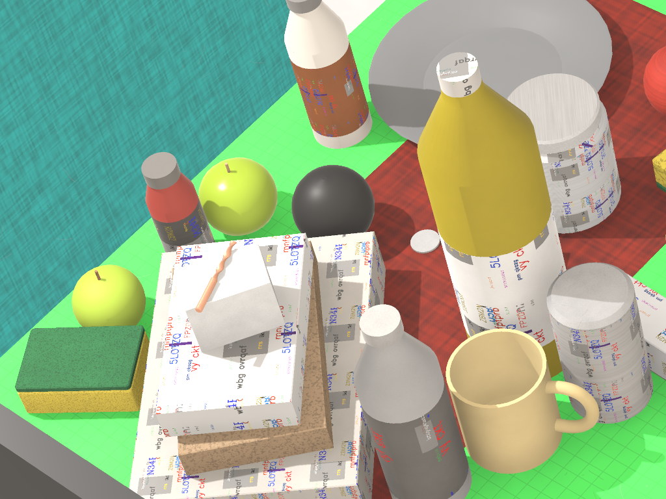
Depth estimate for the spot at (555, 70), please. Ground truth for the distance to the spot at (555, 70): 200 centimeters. 200 centimeters
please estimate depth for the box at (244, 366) 174 centimeters
